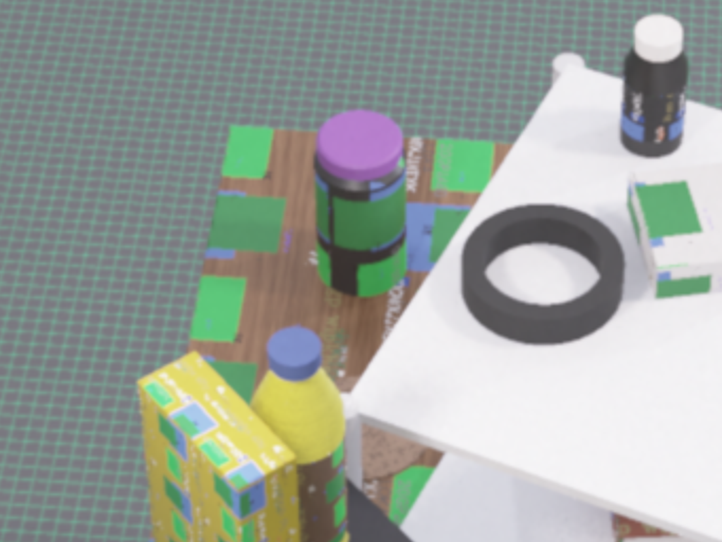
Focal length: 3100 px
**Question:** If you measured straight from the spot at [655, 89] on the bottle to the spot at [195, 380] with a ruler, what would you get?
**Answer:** roughly 0.44 metres

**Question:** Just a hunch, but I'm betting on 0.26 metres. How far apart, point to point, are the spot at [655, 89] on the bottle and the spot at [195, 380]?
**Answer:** roughly 0.44 metres

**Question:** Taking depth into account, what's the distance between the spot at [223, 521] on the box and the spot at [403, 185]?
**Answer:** roughly 0.54 metres

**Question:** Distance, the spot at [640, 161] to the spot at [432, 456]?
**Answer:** roughly 0.26 metres

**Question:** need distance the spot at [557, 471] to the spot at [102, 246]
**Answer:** roughly 1.41 metres

